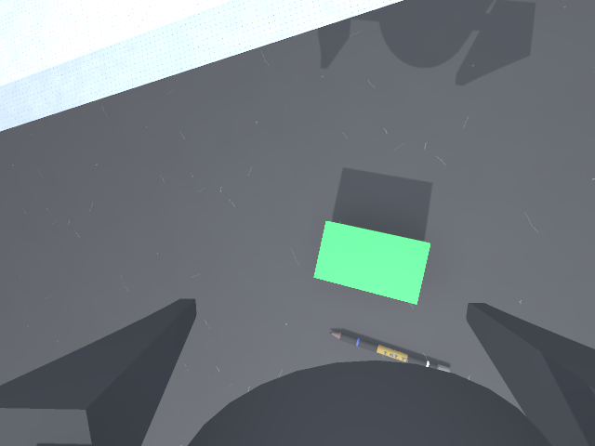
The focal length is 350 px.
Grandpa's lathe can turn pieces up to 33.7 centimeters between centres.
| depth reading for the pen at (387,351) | 33.3 centimeters |
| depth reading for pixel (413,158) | 33.8 centimeters |
